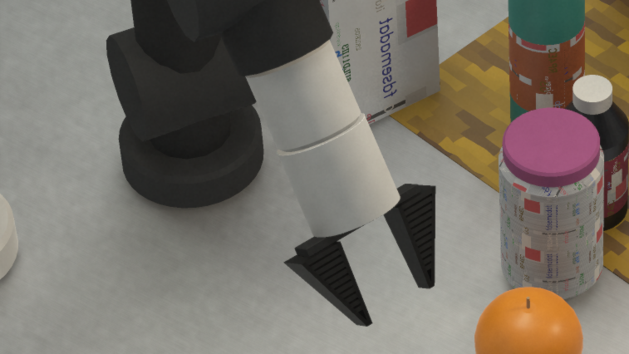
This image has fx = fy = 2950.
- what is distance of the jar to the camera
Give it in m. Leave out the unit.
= 2.16
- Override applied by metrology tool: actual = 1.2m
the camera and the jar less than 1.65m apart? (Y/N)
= Y
